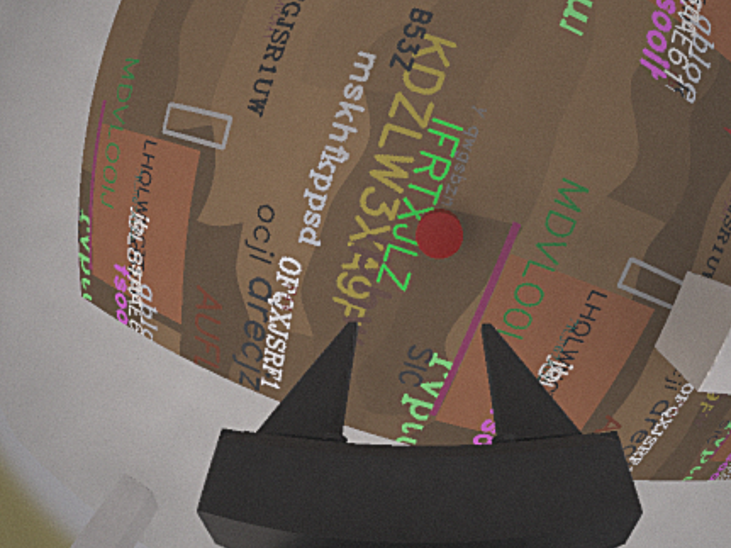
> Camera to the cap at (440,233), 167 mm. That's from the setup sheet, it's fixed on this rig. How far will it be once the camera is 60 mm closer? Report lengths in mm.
107
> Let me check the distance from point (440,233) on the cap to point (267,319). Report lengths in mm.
120
